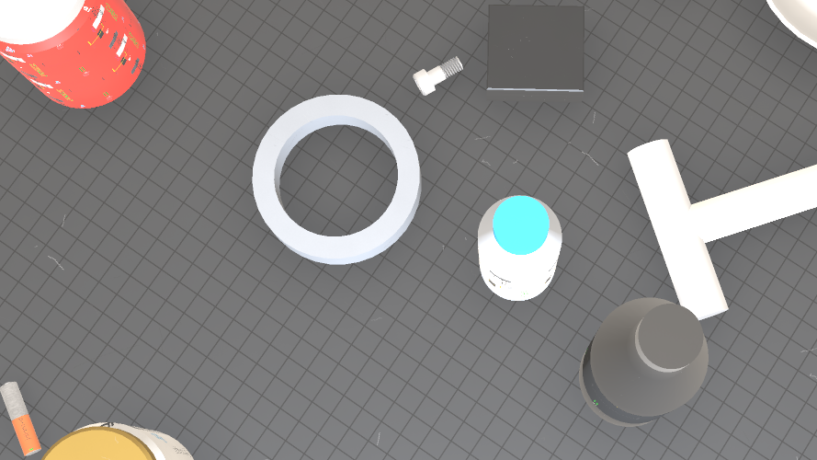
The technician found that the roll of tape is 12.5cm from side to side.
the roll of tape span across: 12.5cm
